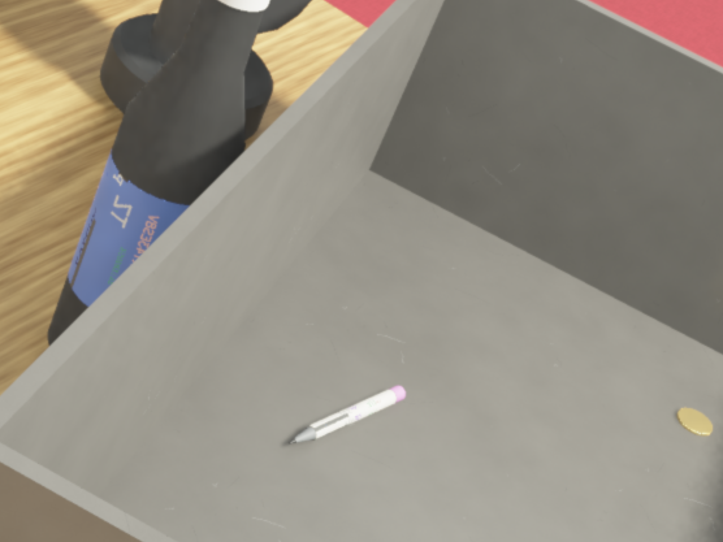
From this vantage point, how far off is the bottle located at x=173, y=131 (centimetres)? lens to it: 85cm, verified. 85 cm from the camera.
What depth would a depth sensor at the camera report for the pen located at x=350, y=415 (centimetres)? It's 96.4 cm away.
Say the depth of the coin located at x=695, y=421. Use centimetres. 109.1 cm from the camera.
